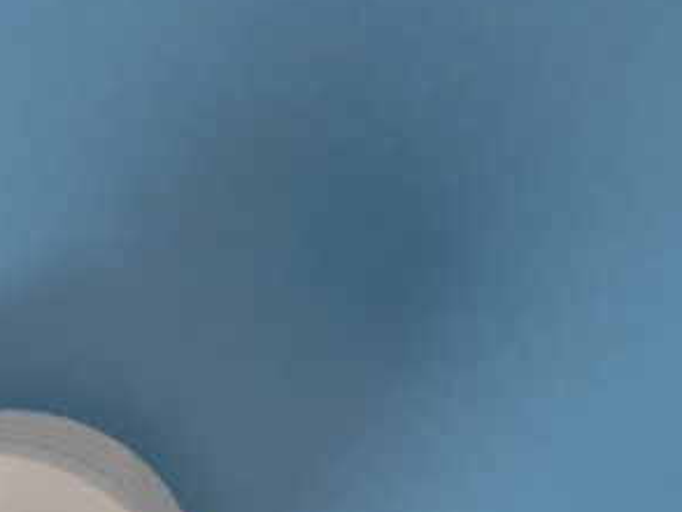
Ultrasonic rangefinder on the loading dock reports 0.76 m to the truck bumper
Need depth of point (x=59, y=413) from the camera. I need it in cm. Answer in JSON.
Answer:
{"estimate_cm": 22.8}
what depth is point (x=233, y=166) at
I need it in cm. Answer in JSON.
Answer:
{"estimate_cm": 21.3}
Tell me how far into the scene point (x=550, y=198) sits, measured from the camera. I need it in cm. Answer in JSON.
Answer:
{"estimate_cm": 21.3}
